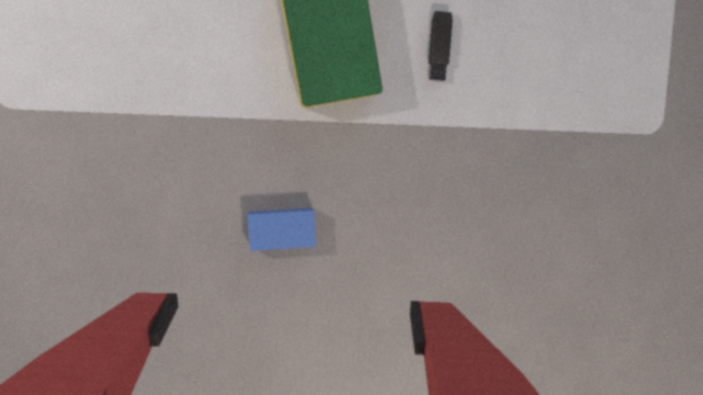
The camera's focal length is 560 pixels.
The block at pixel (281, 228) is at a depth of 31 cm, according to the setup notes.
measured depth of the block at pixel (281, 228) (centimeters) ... 31
